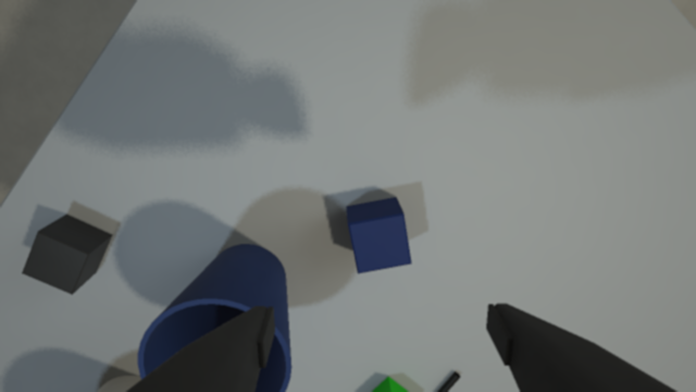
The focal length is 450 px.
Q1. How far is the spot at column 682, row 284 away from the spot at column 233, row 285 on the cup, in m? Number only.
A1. 0.342

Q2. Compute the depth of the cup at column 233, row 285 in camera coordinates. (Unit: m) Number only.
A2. 0.249

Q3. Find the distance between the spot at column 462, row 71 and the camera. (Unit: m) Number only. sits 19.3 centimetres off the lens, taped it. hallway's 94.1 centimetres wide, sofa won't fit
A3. 0.193

